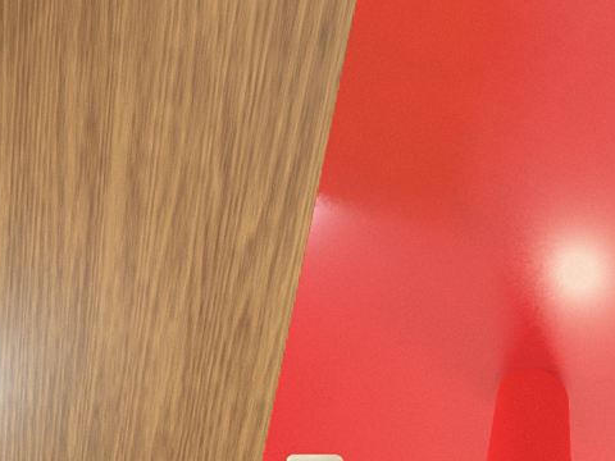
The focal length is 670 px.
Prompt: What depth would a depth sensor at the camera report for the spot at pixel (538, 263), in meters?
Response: 0.803 meters

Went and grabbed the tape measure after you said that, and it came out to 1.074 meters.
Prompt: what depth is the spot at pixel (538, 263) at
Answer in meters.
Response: 1.074 meters

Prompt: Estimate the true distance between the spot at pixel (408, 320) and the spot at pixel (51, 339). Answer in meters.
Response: 0.902 meters

